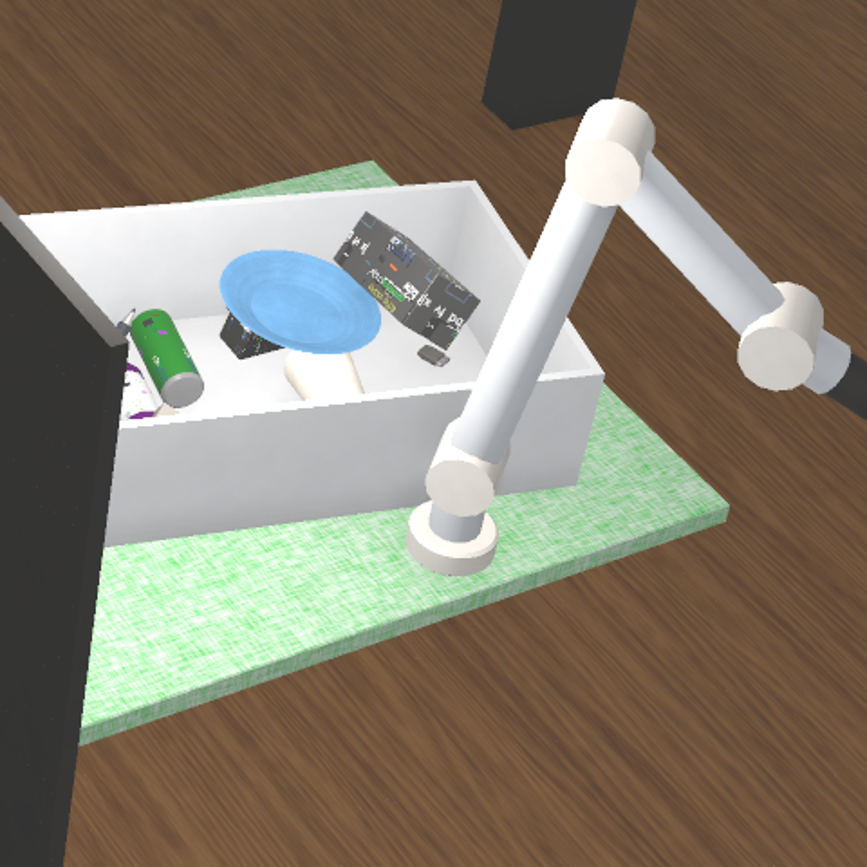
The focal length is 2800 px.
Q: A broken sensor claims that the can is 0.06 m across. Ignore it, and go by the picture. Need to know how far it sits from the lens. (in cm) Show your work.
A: True size ≈ 5.1 cm
Edge pixels: (146, 368), (185, 348)
Apparent size = √((185 − 146)² + (368 − 348)²) = 44 px
Depth = focal length × true size / apparent size = 2800 × 5.1 / 44 = 324.5 cm
